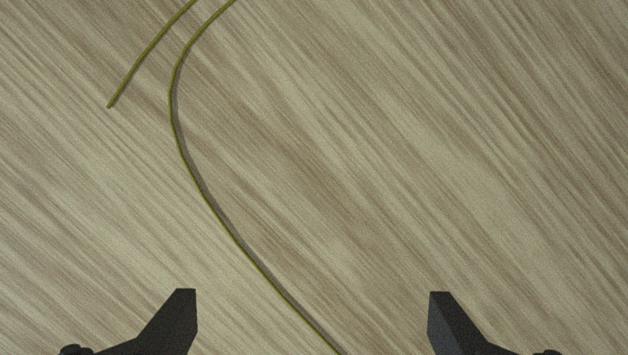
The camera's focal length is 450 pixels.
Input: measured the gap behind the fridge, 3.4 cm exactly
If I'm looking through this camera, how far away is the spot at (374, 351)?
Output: 41 cm
